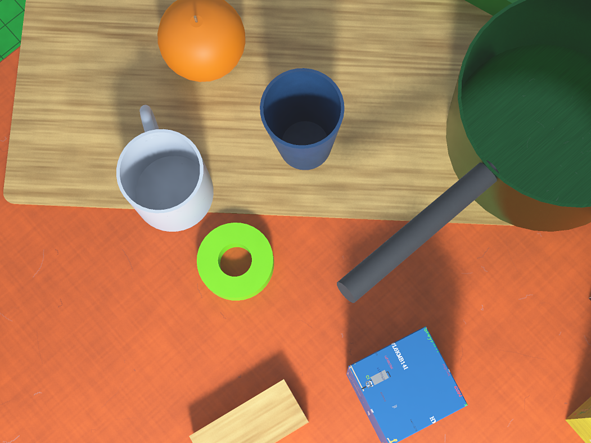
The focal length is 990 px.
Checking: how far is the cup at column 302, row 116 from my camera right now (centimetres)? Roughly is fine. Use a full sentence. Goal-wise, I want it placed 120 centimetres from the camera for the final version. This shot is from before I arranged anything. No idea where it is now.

Along the camera's viewing axis, the cup at column 302, row 116 is 96 centimetres out.

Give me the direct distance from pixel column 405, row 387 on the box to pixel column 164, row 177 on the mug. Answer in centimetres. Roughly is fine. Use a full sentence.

Between pixel column 405, row 387 on the box and pixel column 164, row 177 on the mug, the distance is 32 centimetres.

